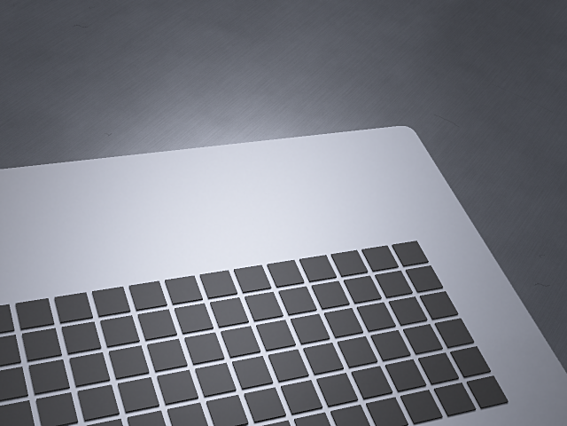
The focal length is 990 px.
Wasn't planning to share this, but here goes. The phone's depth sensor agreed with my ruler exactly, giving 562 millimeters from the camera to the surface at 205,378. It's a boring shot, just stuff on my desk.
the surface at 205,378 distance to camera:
562 millimeters
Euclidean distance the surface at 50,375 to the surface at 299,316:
153 millimeters
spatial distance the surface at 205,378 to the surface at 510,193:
302 millimeters
